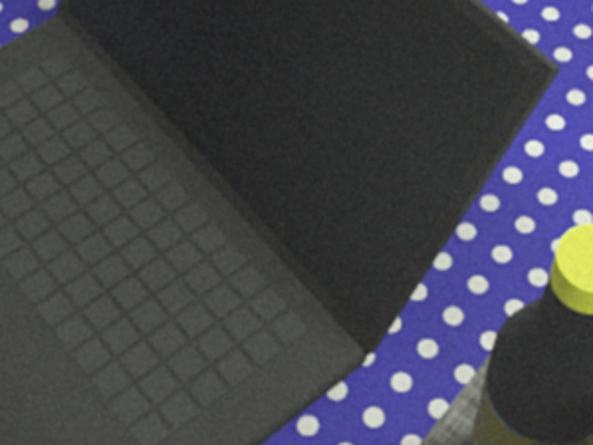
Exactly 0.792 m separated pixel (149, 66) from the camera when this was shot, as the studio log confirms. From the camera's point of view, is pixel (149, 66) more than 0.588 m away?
Yes
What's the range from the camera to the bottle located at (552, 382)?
0.521 m
